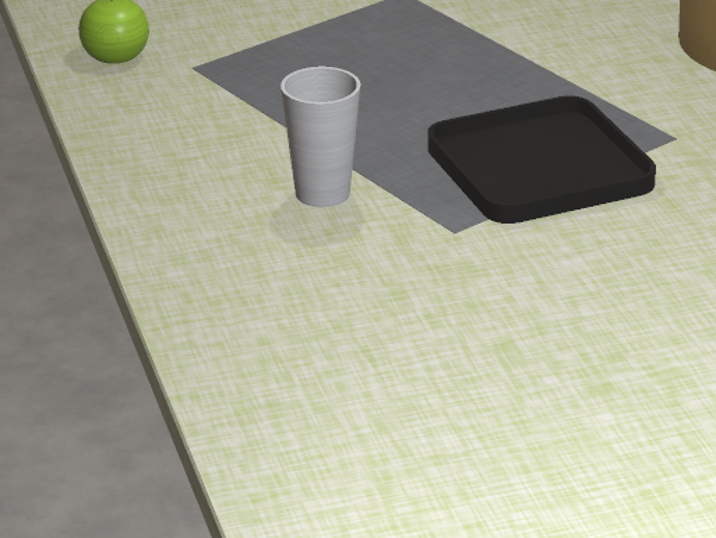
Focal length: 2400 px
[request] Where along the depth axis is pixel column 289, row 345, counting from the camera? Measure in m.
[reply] Roughly 1.84 meters
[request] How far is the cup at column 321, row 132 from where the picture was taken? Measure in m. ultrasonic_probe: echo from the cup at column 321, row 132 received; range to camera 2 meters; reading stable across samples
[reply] 2 meters
